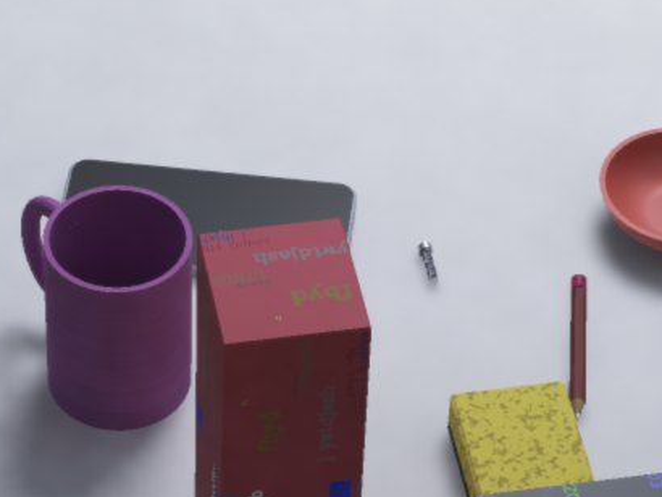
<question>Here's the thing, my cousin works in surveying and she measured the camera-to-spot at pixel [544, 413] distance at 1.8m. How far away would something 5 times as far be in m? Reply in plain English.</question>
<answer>It works out to 9m.</answer>
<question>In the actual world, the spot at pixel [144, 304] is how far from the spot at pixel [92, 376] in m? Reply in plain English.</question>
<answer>0.06m</answer>
